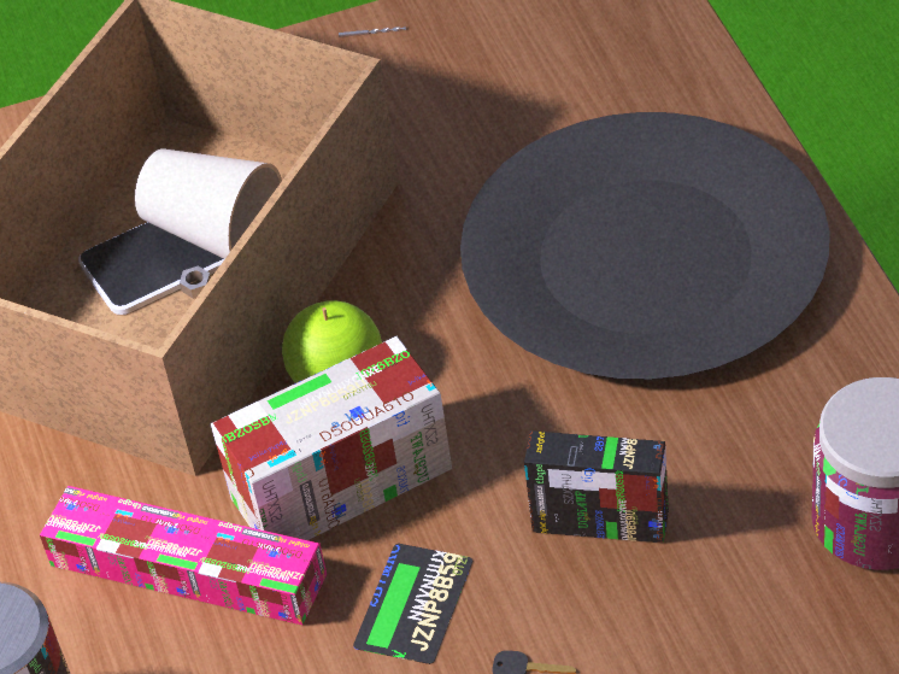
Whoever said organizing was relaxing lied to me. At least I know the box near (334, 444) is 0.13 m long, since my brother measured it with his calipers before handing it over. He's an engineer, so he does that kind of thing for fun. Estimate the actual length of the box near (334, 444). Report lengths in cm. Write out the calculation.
True size ≈ 13.0 cm (given)
There's nothing to calculate: the length is 13.0 cm.
